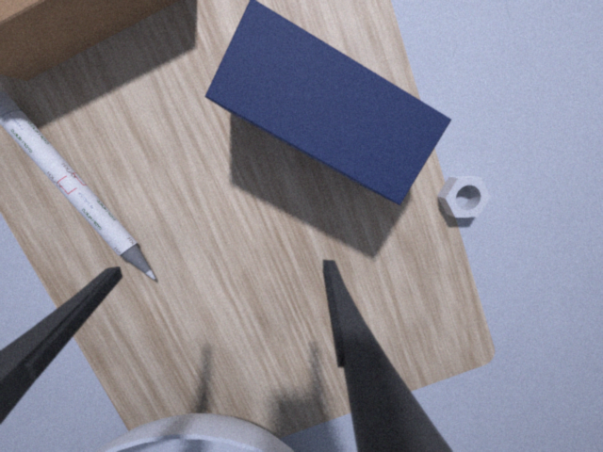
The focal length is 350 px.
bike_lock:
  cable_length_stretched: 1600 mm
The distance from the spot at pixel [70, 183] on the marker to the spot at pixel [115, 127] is 44 mm.
